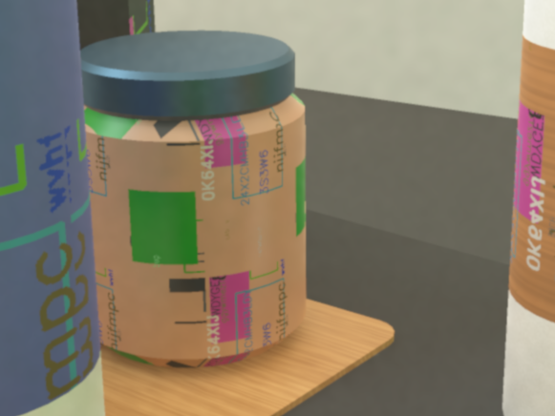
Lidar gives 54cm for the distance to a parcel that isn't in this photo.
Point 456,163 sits 296.9cm from the camera.
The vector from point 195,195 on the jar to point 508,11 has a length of 306.3cm.
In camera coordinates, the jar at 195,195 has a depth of 35.8cm.
